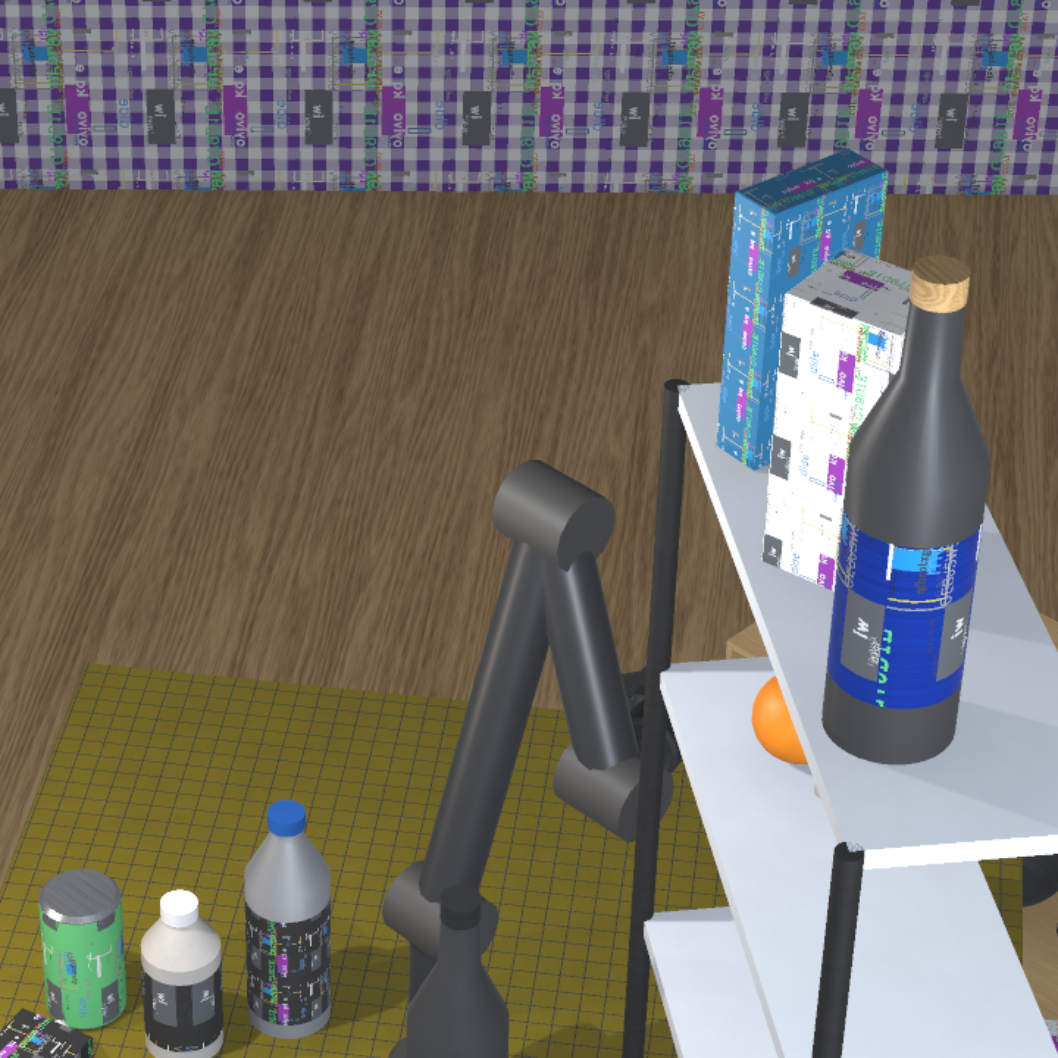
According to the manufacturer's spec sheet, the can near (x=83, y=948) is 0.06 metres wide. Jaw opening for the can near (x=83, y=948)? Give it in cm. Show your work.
True span = 6.0 cm (your figure)
Answer: 6.0 cm
